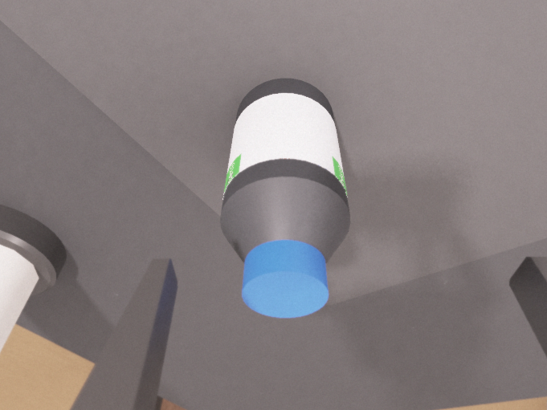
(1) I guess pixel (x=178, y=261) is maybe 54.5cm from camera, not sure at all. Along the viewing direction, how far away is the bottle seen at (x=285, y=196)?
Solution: 13.6cm
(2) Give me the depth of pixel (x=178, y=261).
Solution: 30.5cm
